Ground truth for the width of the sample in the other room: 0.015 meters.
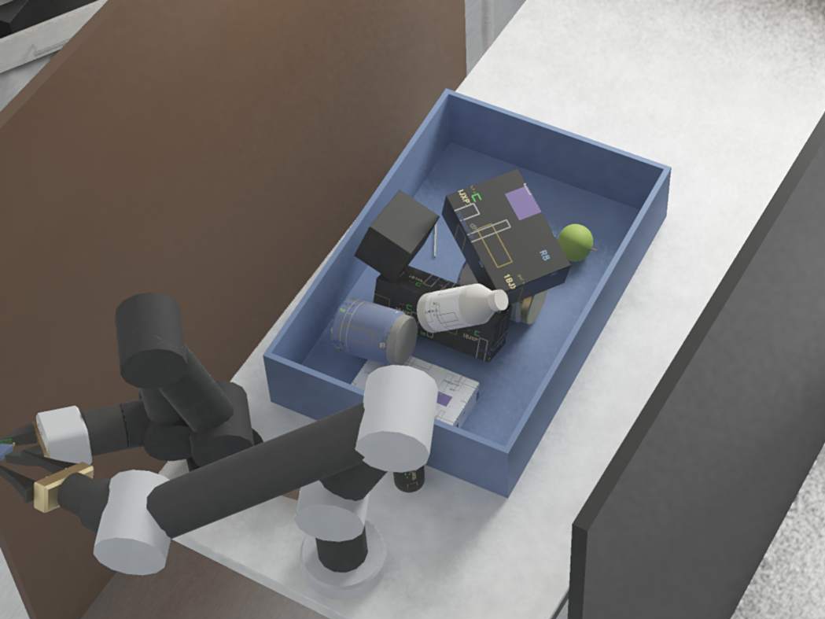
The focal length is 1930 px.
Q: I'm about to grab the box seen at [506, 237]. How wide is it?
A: 0.14 meters
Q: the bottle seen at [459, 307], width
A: 0.06 meters
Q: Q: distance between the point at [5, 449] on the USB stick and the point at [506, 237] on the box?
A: 0.79 meters
